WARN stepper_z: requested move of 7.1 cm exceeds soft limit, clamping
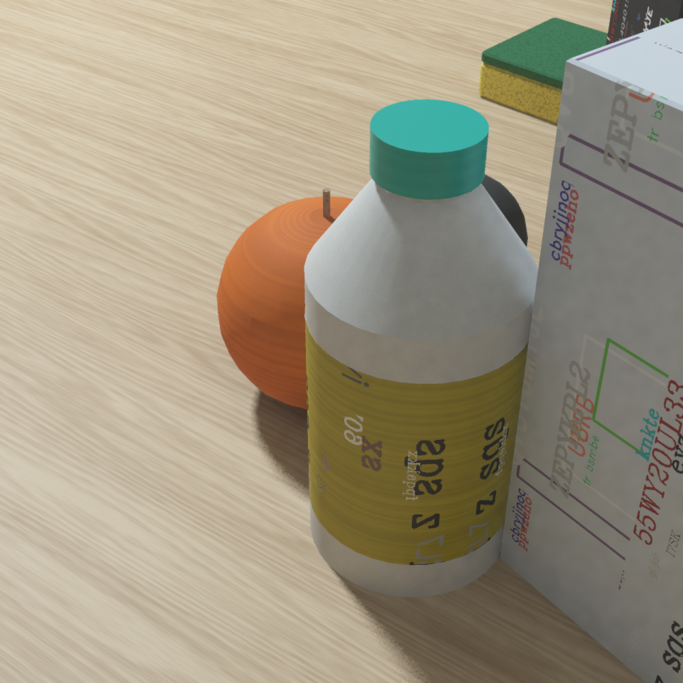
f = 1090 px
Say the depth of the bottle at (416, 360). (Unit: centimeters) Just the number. 28
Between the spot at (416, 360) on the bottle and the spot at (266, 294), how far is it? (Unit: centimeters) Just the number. 9.6
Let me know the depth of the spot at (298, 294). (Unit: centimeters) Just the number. 35.9
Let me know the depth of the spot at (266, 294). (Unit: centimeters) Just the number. 36.3
